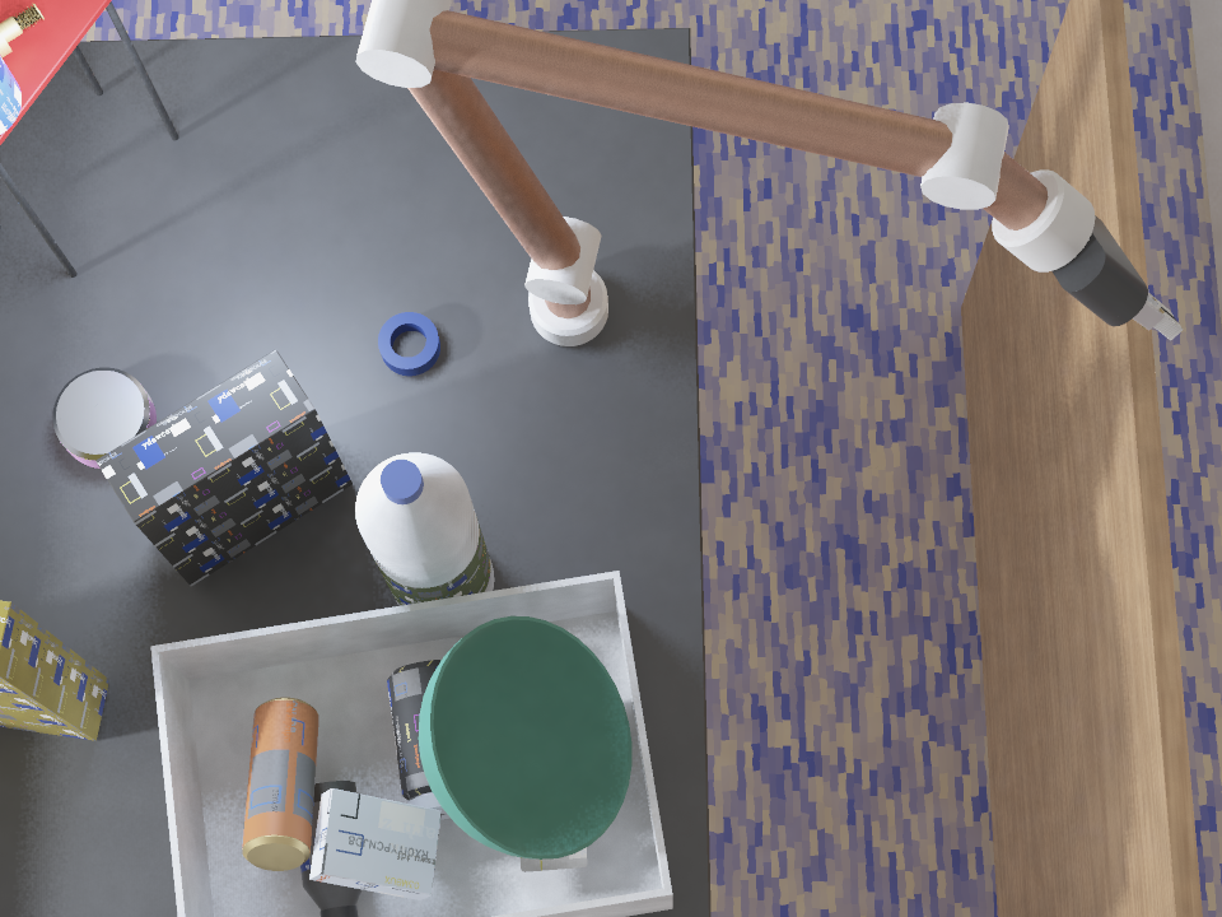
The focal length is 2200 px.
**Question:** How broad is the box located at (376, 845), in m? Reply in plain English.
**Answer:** The width across the box located at (376, 845) works out to 0.1m.

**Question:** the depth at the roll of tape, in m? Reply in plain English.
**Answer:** The camera is separated from the roll of tape by 1.95m.

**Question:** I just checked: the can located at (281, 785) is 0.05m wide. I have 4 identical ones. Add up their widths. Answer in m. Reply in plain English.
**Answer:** That comes to 0.2m.

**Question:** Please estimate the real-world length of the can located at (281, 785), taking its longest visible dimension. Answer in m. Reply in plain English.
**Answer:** The overall length of the can located at (281, 785) works out to 0.14m.

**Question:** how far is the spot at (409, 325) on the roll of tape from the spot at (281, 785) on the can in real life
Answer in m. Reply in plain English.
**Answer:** A straight line from the spot at (281, 785) on the can to the spot at (409, 325) on the roll of tape would be 0.43m long.

